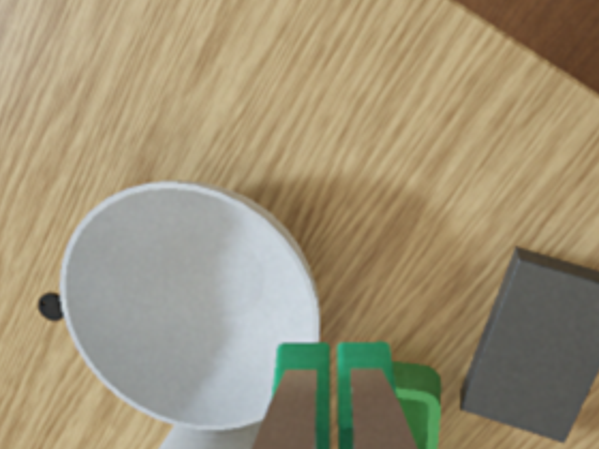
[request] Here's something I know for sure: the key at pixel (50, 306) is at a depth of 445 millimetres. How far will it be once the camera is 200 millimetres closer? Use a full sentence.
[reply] It works out to 245 millimetres.
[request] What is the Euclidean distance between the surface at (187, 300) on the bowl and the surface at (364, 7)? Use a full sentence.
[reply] A string stretched from the surface at (187, 300) on the bowl to the surface at (364, 7) would measure 224 millimetres.
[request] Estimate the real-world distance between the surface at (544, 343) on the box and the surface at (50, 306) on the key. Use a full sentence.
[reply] A straight line from the surface at (544, 343) on the box to the surface at (50, 306) on the key would be 337 millimetres long.
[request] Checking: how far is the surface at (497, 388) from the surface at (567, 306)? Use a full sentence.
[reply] A straight line from the surface at (497, 388) to the surface at (567, 306) would be 68 millimetres long.
